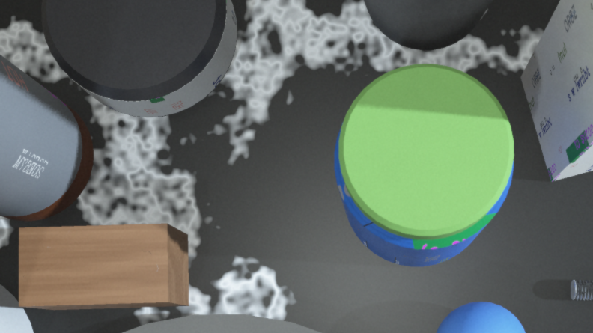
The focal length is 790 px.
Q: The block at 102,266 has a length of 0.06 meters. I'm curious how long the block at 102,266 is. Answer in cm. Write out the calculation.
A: Physical size: about 6.0 cm (as stated)
So the length is 6.0 cm.
